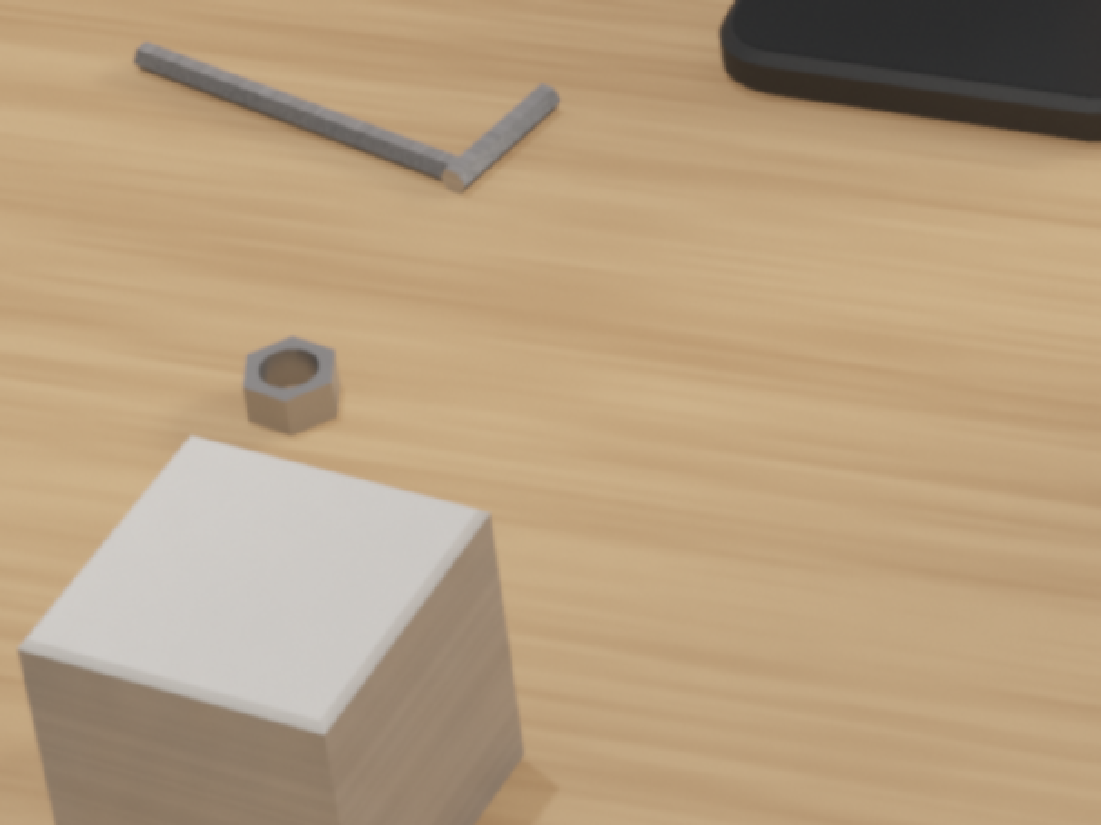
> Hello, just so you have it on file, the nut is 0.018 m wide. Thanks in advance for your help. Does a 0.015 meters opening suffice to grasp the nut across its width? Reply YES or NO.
NO.
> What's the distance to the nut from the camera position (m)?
1.083 meters.
